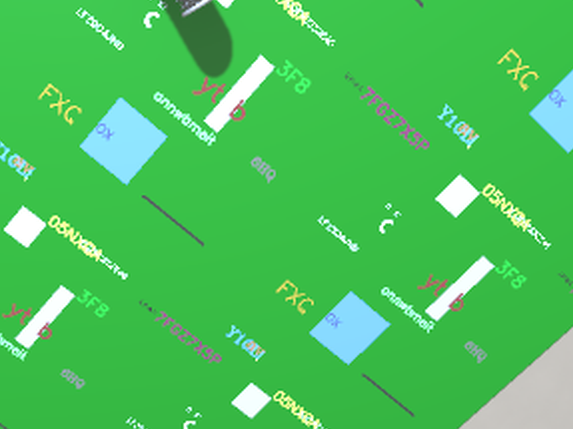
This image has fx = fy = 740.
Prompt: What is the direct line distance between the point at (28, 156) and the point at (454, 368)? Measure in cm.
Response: Approximately 24.9 centimetres.

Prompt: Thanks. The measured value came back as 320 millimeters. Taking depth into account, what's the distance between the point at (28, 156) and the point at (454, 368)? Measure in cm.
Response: 32 centimetres

